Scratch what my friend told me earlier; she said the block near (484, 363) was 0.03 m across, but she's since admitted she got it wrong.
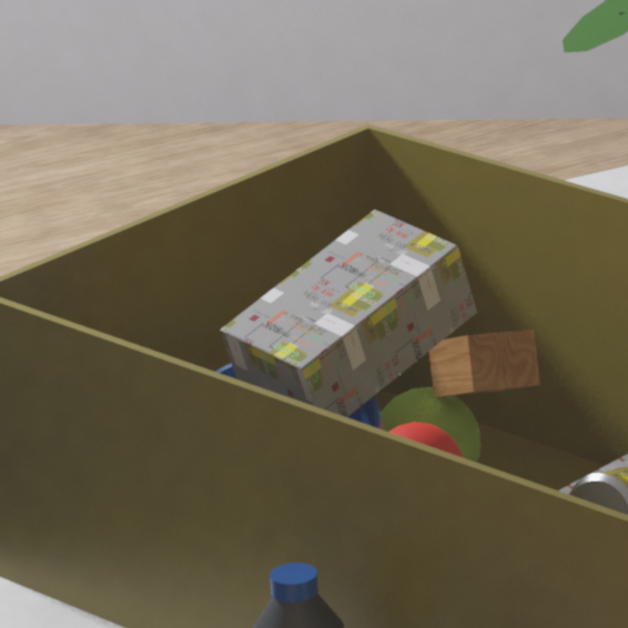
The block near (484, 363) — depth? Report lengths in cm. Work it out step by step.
Real size ~ 4.2 cm
Edge pixels: (481, 334), (486, 392)
Size in pixels = sqrt((486 - 481)**2 + (392 - 334)**2) = 58 px
Focal length ~ 4080 px
Depth = focal length * real size / size in pixels = 4080 * 4.2 / 58 = 295.4 cm
